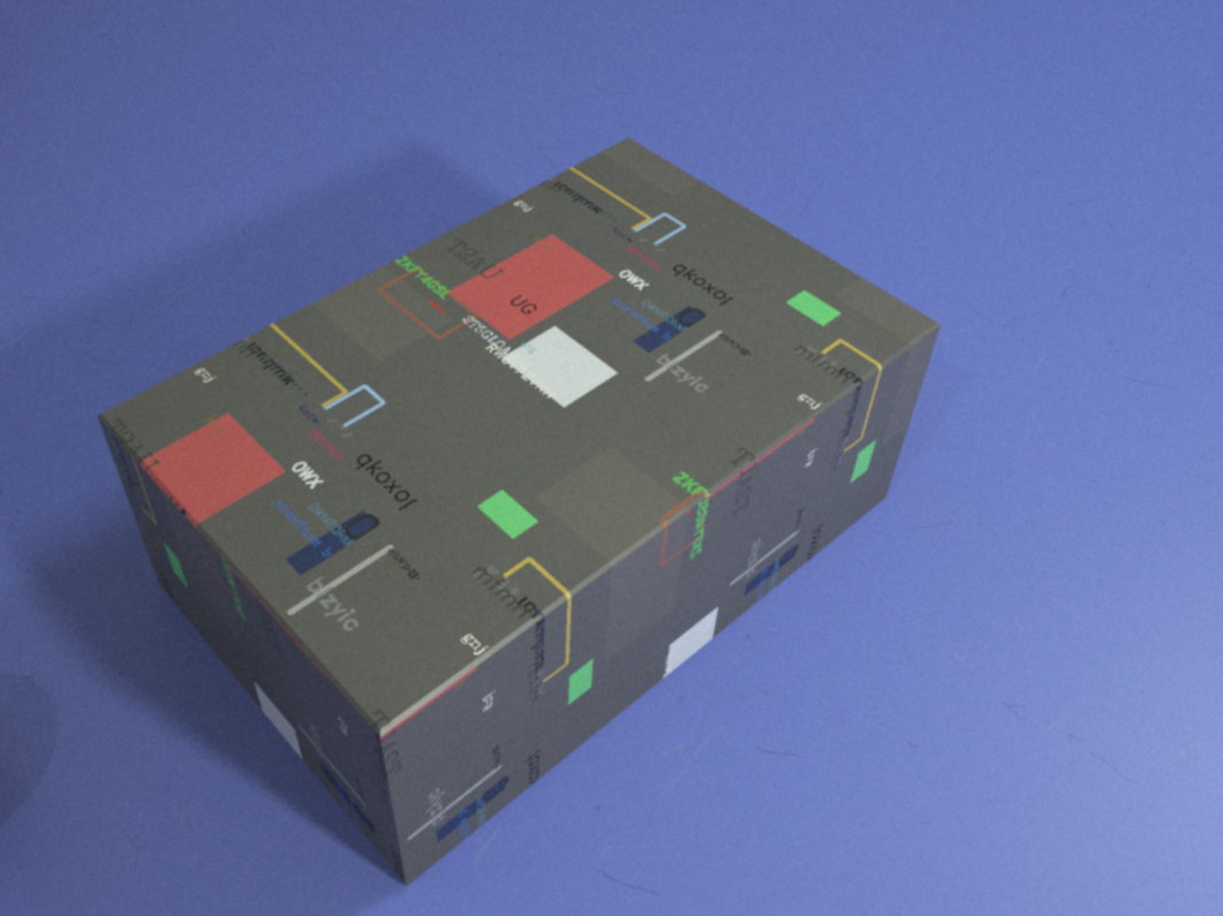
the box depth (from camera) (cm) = 25.4
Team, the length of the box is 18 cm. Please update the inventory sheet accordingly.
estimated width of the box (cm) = 12.5
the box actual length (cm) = 18
